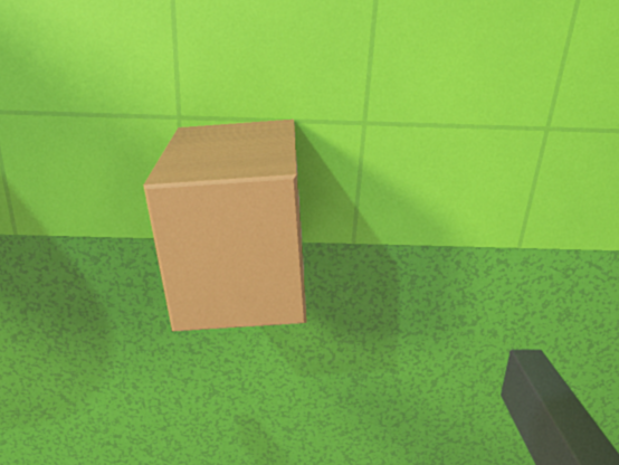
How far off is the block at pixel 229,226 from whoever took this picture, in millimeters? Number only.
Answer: 127
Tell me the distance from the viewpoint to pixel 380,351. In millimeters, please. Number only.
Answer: 202
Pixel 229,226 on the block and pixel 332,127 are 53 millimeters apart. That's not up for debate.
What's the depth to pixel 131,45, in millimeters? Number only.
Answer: 151
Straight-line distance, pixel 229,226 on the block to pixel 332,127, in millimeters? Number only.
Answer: 53
